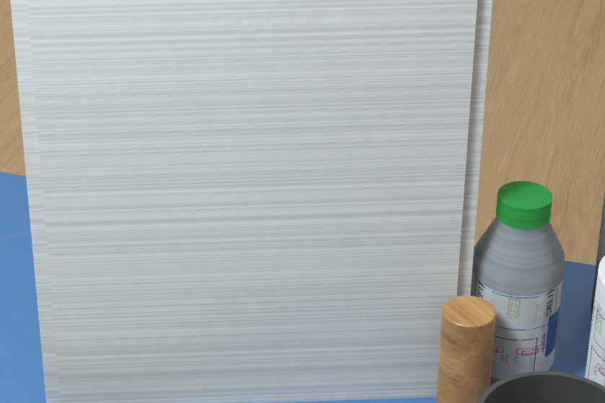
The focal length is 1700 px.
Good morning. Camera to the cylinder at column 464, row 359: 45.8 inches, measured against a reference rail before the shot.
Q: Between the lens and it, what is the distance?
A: 45.8 inches
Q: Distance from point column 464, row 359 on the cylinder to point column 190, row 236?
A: 8.1 inches
